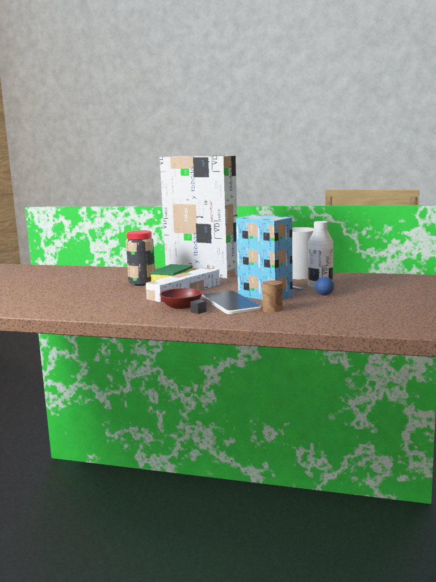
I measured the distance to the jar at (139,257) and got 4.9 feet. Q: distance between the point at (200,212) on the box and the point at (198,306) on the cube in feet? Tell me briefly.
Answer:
Straight line: 1.2 feet.
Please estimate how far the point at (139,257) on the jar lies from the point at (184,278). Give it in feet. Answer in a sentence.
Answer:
It comes to 0.5 feet.
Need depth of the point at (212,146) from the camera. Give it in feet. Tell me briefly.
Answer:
15 feet.
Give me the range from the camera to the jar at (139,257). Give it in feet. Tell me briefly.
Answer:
4.9 feet.
